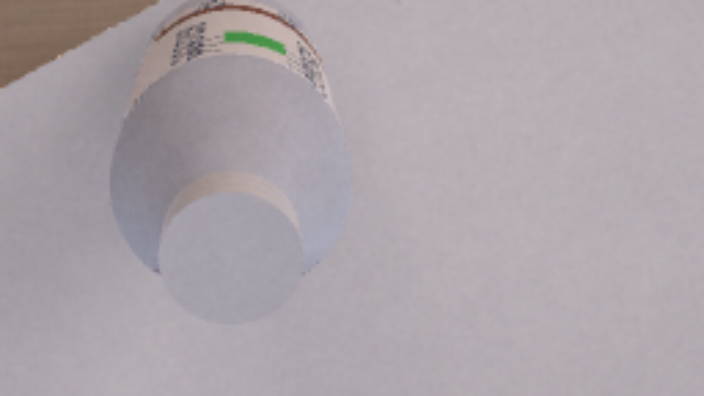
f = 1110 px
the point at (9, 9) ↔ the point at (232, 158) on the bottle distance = 142 mm
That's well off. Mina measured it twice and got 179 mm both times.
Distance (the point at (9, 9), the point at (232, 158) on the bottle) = 179 mm
